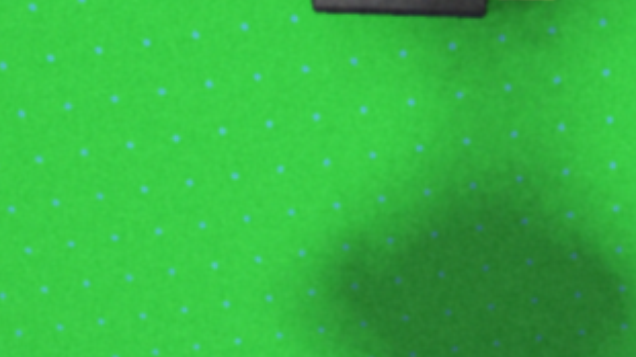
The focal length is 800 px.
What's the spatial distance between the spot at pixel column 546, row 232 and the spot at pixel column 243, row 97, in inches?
4.1
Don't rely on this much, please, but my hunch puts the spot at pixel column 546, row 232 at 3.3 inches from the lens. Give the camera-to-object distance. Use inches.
9.8
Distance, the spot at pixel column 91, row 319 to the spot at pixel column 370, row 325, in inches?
3.7
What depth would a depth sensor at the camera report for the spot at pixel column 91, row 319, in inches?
11.2
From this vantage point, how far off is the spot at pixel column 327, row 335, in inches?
10.8
